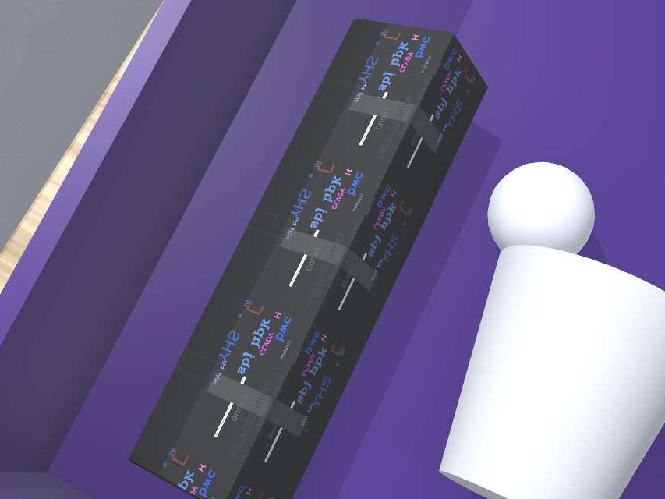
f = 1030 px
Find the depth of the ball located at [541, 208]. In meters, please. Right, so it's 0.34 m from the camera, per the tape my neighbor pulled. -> I'll go with the given 0.34 m.
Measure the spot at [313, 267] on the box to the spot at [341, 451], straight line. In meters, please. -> 0.073 m
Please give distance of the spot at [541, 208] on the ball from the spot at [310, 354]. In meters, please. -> I get 0.091 m.
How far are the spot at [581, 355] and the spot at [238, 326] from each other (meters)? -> I get 0.107 m.
